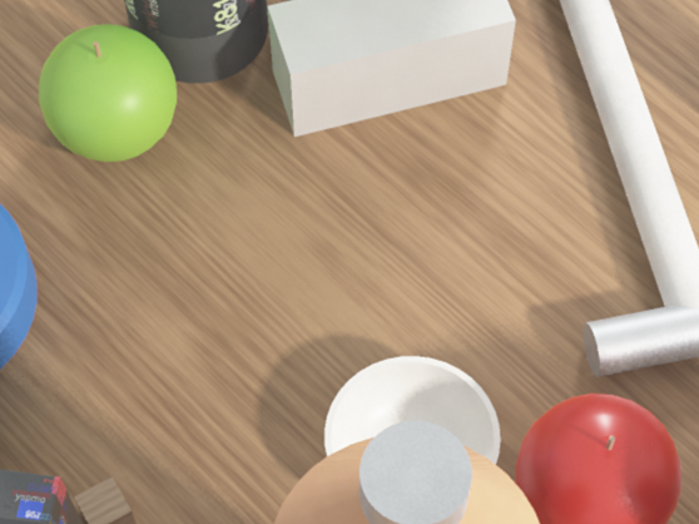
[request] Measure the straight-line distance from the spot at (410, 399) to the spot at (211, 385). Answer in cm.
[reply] Approx. 9.9 centimetres
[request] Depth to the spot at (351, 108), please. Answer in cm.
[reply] Approx. 83 centimetres
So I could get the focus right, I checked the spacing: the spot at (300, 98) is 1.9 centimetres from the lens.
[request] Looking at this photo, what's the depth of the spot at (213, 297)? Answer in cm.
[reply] Approx. 79 centimetres
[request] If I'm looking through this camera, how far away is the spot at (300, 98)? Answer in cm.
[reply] 1.9 centimetres can't be right. It looks like about 80.8 centimetres.
